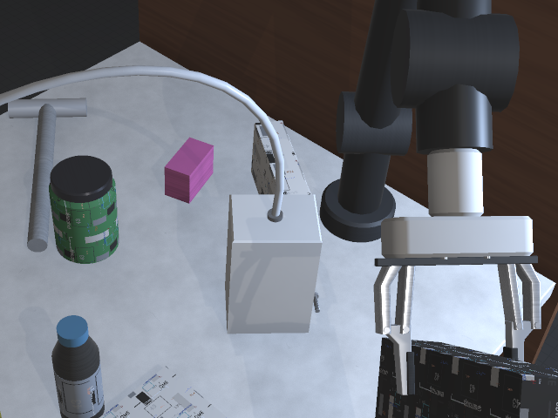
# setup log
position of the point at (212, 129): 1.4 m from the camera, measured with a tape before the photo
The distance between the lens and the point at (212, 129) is 1.4 m.
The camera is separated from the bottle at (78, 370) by 0.941 m.
